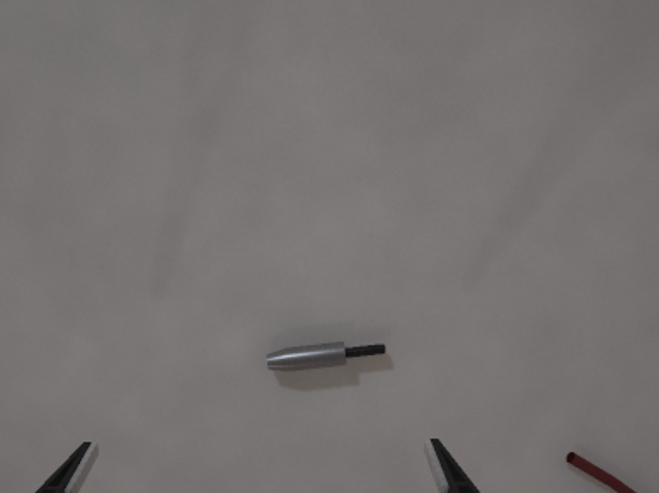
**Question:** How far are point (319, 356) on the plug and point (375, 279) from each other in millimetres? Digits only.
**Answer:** 32

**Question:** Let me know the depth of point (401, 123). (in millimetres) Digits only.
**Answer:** 191

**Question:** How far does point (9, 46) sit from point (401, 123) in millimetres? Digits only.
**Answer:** 121

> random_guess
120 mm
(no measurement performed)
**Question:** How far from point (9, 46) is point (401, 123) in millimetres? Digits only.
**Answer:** 121

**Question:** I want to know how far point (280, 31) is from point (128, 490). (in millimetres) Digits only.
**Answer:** 169

